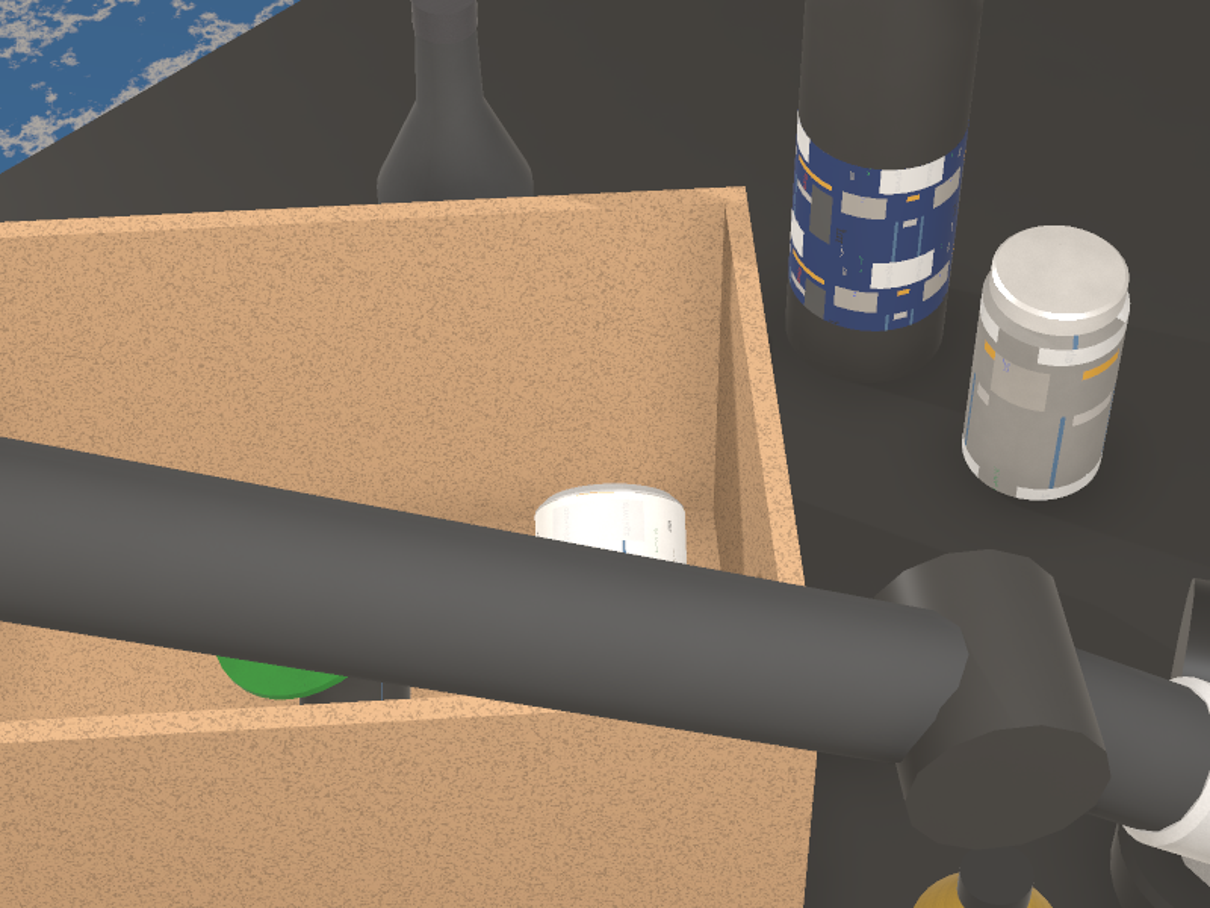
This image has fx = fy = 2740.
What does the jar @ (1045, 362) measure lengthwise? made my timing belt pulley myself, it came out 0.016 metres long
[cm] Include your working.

Depth: about 140.3 cm
Edge pixels: (1028, 498), (1065, 226)
Size in pixels = sqrt((1065 - 1028)^2 + (498 - 226)^2) = 275 px
Physical size = depth * size in pixels / focal length = 140.3 * 275 / 2740 = 14.1 cm
